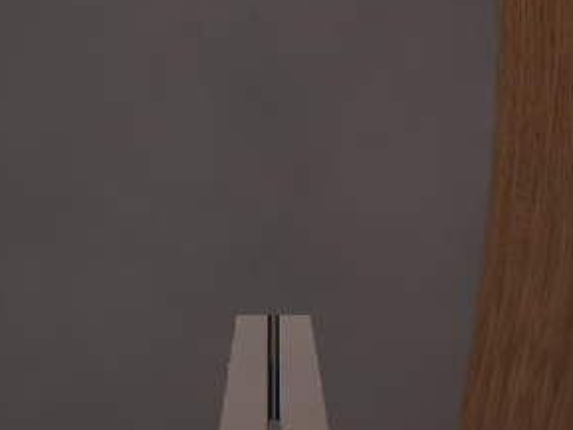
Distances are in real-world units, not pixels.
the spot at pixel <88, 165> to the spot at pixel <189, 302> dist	5cm
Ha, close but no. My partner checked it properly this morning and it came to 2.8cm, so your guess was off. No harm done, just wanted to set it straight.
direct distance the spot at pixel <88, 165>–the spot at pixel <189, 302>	2.8cm
